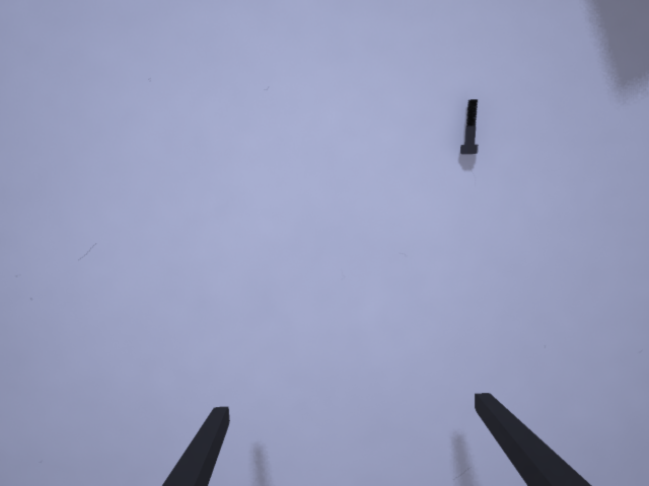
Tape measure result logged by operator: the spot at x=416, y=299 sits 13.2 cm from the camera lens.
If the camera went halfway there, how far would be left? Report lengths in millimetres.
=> 66
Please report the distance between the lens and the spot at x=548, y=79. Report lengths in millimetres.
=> 117
